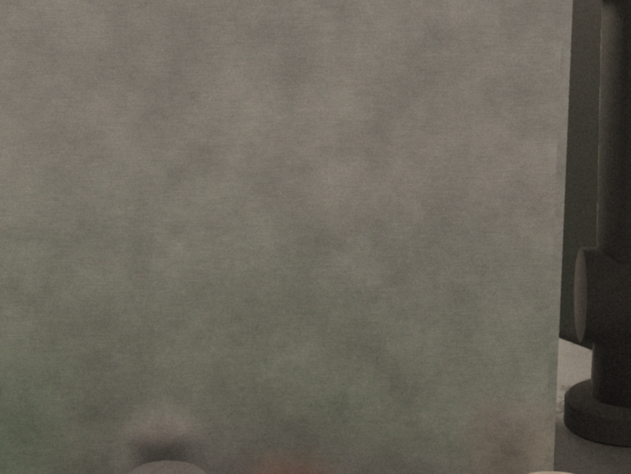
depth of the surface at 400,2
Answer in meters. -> 1.4
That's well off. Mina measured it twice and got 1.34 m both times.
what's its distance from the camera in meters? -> 1.34
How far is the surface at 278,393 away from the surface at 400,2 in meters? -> 0.32
